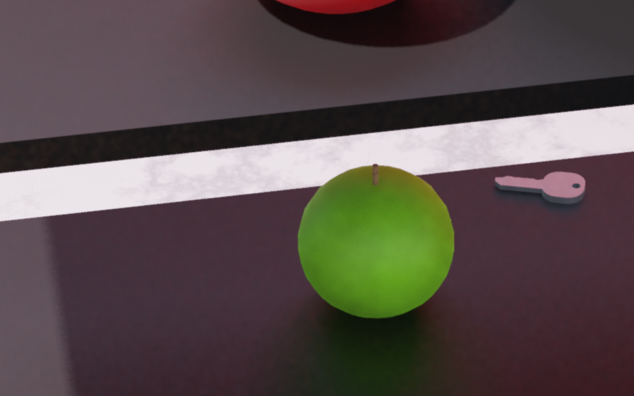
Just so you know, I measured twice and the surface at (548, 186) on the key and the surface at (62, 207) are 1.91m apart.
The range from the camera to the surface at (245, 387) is 1.61m.
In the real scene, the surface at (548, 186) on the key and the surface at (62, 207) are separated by 1.91m, point to point.
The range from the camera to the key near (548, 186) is 1.73m.
